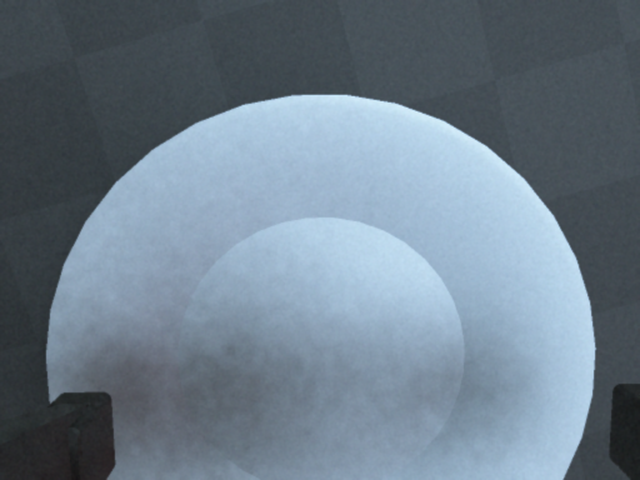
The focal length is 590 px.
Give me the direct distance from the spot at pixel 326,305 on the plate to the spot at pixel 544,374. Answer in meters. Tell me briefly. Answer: Roughly 0.066 m.
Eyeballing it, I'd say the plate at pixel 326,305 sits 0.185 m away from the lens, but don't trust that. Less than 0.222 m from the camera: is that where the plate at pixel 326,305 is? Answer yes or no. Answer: Yes.
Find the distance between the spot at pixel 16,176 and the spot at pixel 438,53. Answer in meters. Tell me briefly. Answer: Close to 0.128 m.
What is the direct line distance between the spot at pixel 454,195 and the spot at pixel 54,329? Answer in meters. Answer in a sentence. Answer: I'd say 0.117 m.
